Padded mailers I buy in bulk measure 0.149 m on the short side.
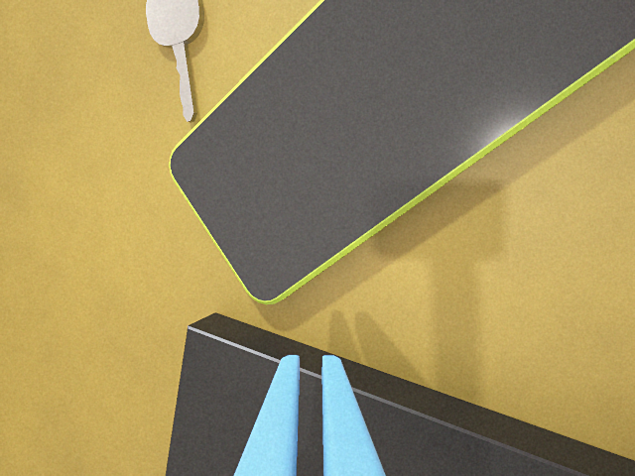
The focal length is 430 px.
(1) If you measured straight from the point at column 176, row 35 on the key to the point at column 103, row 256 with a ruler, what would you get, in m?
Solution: 0.107 m.
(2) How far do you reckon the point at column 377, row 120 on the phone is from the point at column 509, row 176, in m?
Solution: 0.047 m.
